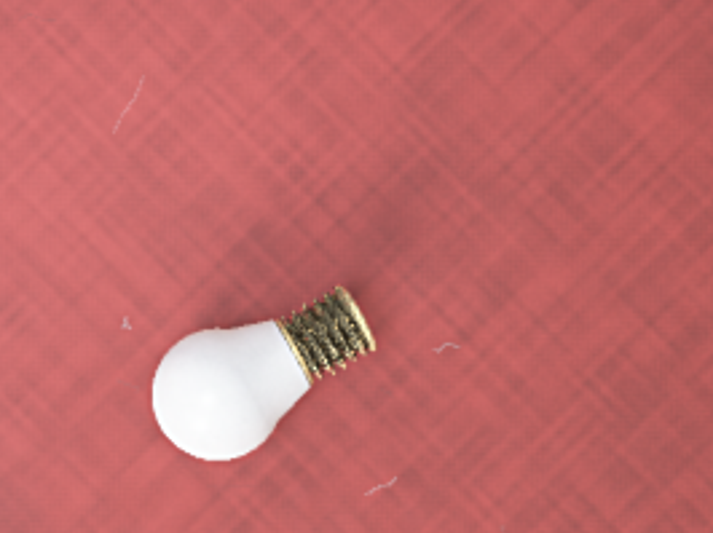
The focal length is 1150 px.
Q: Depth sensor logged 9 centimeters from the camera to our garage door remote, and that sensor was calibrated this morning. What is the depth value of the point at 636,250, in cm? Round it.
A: 23
